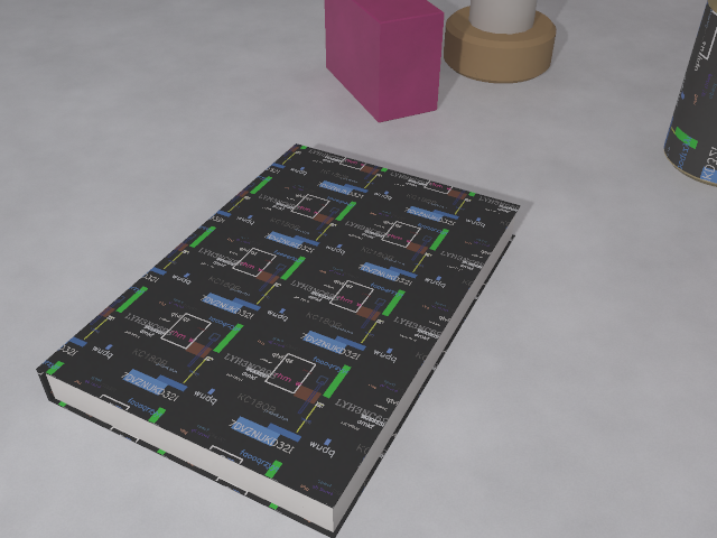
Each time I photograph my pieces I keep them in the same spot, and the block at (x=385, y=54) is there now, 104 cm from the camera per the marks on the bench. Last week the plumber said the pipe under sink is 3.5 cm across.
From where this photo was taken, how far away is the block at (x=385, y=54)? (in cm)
104 cm
